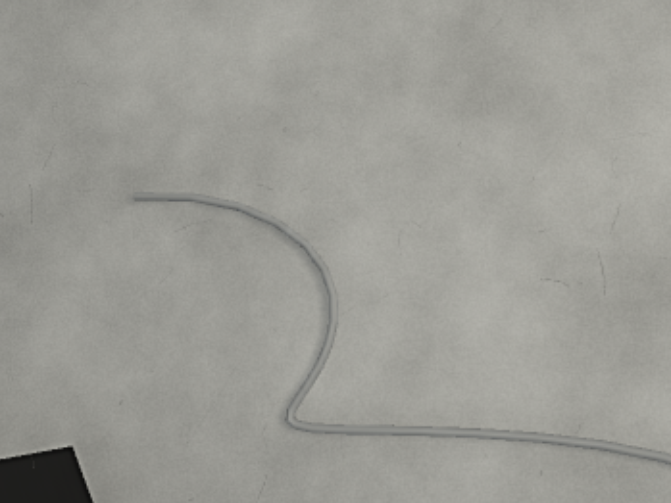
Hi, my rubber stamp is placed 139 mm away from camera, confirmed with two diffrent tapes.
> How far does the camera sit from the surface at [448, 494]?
205 mm
